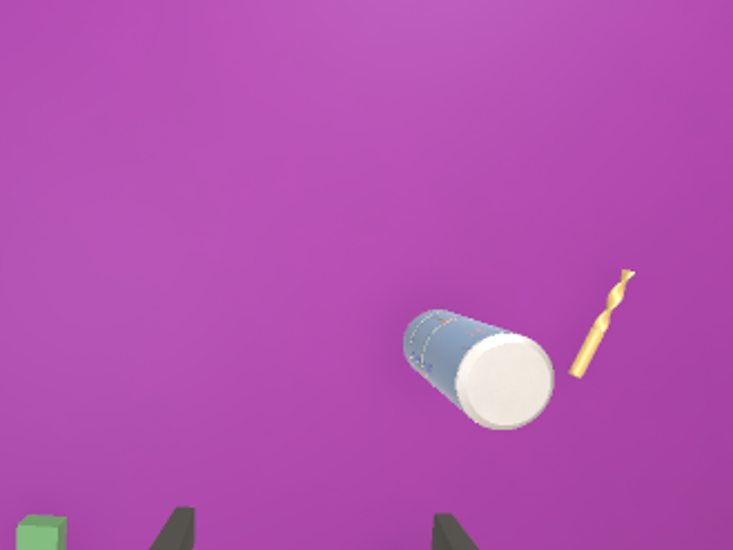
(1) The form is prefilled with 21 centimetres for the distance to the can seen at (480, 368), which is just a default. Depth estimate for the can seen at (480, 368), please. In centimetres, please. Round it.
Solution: 26
